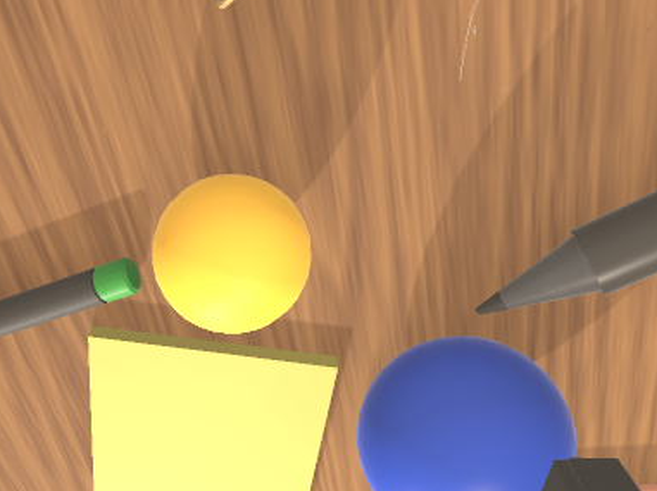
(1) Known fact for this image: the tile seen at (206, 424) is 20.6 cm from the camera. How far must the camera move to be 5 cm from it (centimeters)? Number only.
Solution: 15.6
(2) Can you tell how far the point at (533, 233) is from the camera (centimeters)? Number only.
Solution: 18.2
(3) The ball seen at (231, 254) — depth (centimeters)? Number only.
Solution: 14.4
